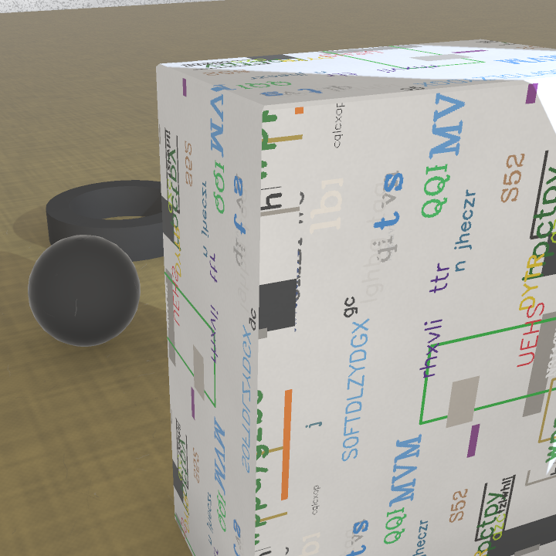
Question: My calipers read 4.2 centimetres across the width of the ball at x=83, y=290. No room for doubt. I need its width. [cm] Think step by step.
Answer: Physical size = 4.2 cm, as given
Answer: 4.2 cm
